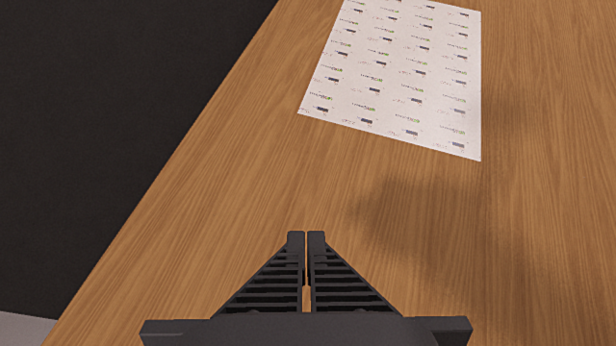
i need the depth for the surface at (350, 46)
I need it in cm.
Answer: About 42.5 cm
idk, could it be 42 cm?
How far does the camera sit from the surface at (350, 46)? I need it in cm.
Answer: About 42.5 cm
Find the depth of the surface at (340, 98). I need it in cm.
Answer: About 37.4 cm
